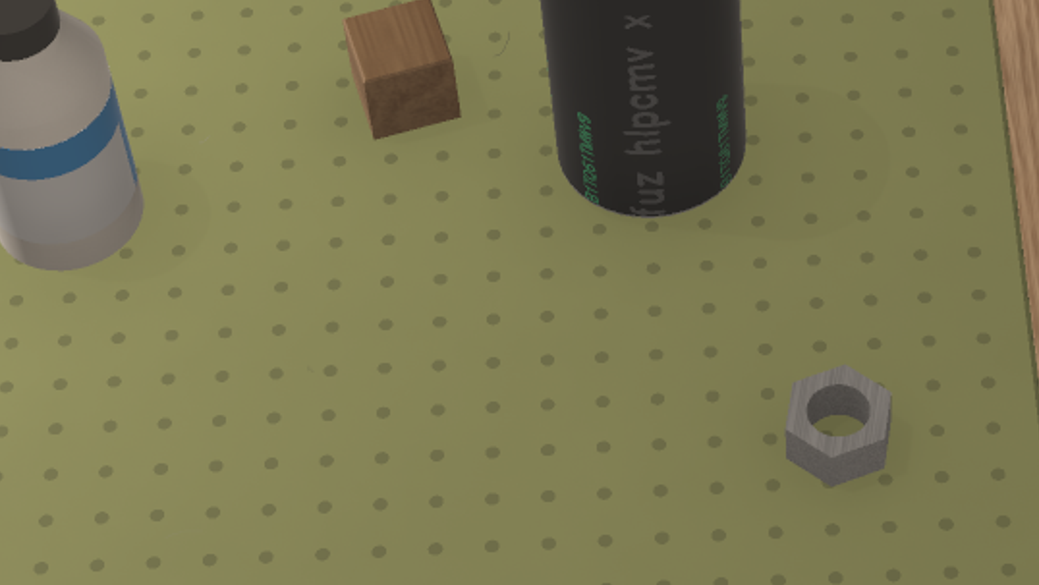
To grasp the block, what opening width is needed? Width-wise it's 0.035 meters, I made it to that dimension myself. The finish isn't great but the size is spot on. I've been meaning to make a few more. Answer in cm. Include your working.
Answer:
Real size ~ 3.5 cm (from the question)
There's nothing to calculate: the width is 3.5 cm.
